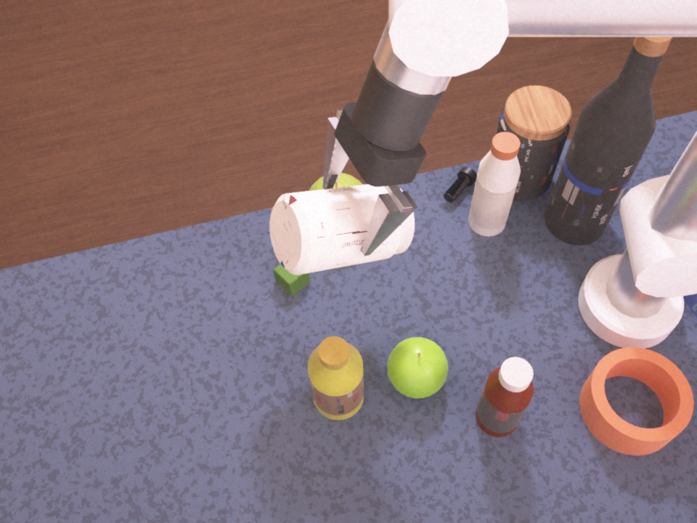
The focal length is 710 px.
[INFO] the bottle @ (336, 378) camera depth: 0.692 metres
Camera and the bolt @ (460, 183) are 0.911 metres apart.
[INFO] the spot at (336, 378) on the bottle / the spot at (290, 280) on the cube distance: 0.175 metres
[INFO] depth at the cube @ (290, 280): 0.83 metres
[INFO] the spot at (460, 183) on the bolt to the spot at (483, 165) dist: 0.107 metres
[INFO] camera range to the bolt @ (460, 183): 0.911 metres
